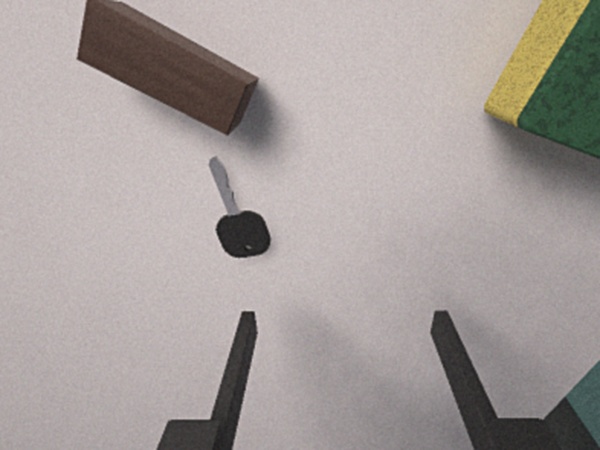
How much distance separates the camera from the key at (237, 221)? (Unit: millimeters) 167
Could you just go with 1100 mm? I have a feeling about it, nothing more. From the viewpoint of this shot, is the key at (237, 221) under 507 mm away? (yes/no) yes
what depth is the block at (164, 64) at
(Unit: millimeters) 114
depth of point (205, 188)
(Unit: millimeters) 162
